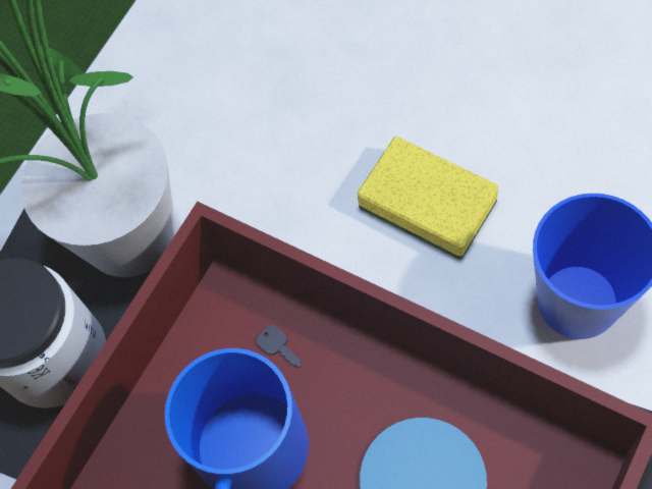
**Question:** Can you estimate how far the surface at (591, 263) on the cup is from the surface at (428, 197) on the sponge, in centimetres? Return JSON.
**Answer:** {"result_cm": 14}

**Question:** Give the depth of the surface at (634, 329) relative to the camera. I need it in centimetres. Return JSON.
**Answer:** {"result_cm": 80.9}

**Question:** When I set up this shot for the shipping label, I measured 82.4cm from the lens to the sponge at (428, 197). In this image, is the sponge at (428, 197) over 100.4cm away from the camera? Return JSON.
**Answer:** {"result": false}

